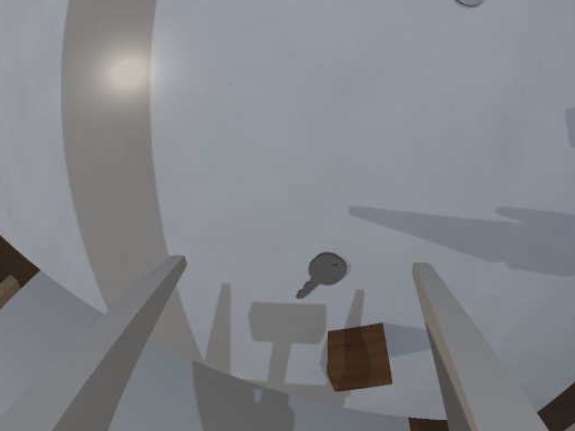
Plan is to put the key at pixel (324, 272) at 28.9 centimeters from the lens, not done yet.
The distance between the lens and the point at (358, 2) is 13.3 centimeters.
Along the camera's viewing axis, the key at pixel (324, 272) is 20.9 centimeters out.
